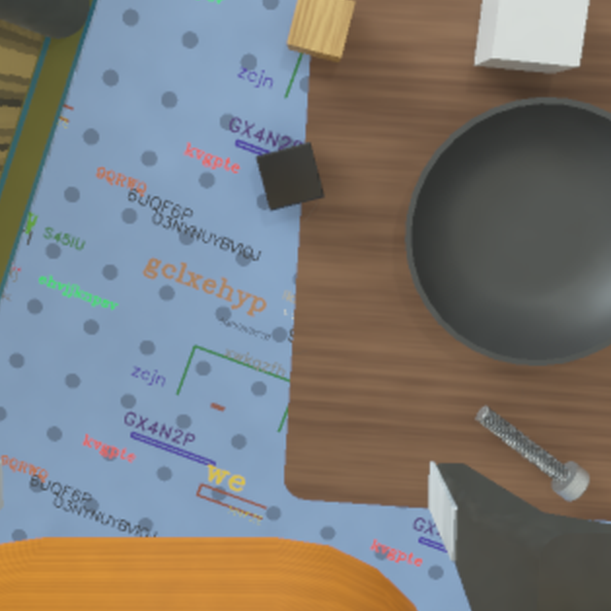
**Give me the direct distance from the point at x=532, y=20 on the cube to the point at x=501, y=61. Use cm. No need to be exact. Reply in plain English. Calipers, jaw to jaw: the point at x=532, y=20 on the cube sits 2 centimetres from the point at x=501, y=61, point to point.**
It comes to 2 centimetres.

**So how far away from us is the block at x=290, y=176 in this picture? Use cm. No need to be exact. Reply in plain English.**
It's 34 centimetres away.

